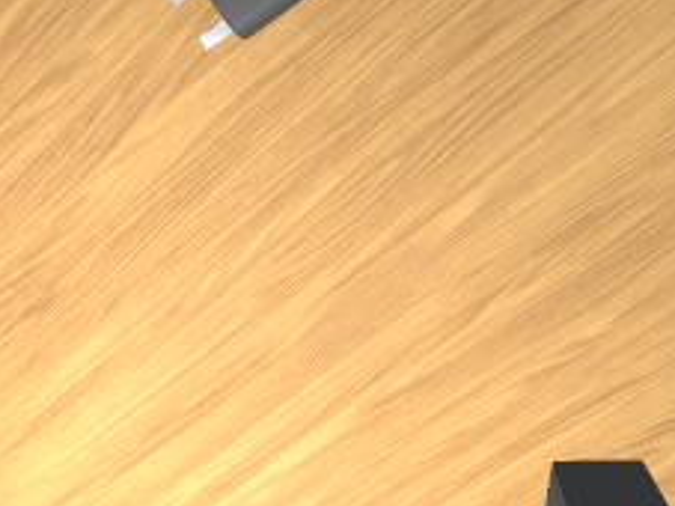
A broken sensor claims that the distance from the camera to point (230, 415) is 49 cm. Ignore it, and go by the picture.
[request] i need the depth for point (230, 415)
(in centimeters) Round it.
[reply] 47
